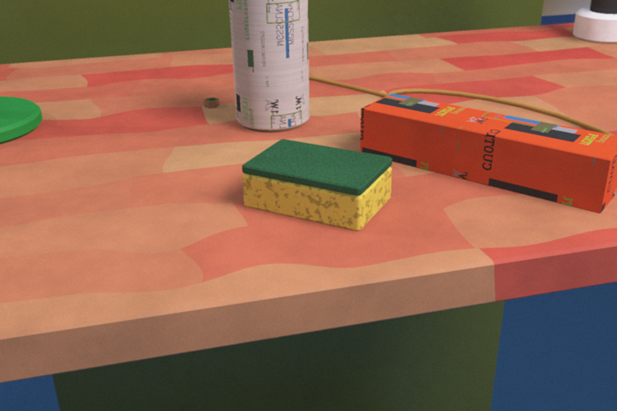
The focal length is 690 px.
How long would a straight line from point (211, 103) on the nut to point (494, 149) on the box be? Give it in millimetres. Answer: 294
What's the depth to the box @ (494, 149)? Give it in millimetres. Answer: 483
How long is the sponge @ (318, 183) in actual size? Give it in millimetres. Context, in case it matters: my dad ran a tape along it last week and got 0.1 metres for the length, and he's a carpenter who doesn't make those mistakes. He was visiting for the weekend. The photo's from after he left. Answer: 100
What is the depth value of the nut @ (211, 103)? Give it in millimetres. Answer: 659
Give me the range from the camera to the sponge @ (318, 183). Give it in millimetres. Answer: 431
